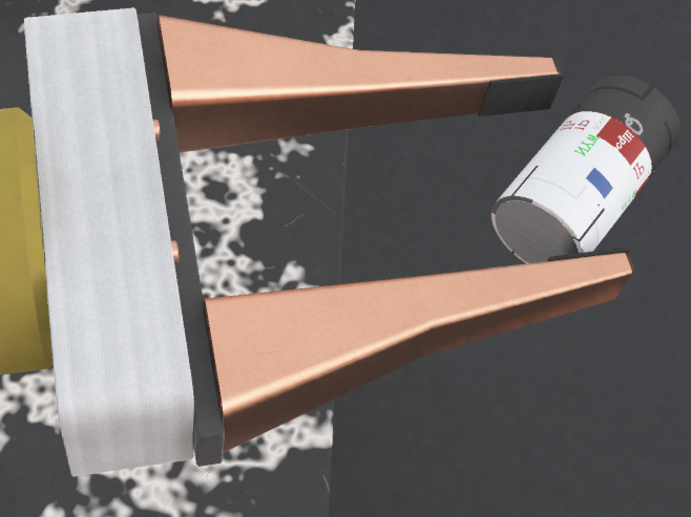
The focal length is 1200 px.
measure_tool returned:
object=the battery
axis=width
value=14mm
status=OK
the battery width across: 14mm
